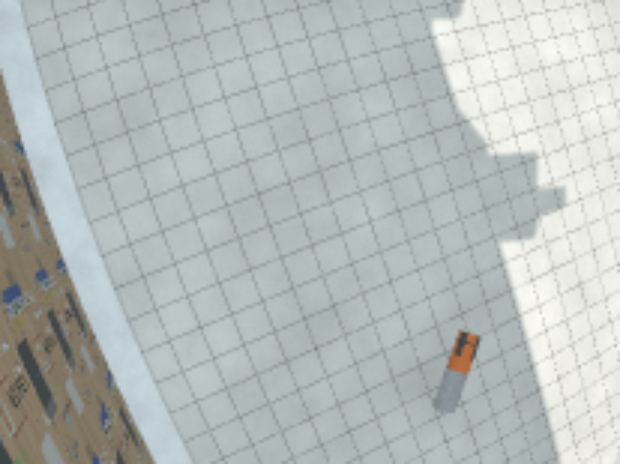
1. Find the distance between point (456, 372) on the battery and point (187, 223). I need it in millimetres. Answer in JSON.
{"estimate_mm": 178}
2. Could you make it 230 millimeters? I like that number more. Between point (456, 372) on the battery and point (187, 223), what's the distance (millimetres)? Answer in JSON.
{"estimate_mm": 178}
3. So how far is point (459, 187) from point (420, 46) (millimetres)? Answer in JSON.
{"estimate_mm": 88}
